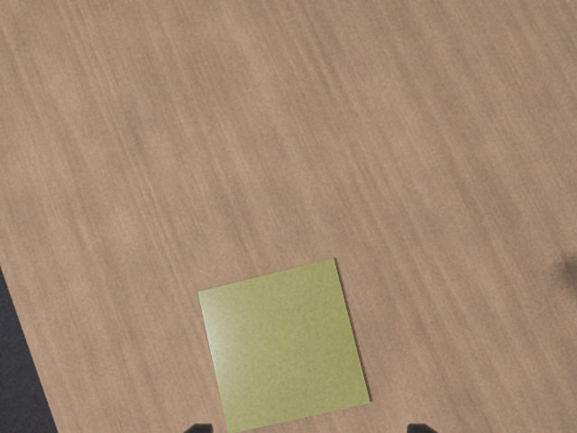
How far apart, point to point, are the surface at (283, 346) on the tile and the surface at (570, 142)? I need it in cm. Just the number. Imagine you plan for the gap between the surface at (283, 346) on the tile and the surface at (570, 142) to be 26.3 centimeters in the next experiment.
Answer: 22.9
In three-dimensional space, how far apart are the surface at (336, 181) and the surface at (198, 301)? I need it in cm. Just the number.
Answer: 12.5
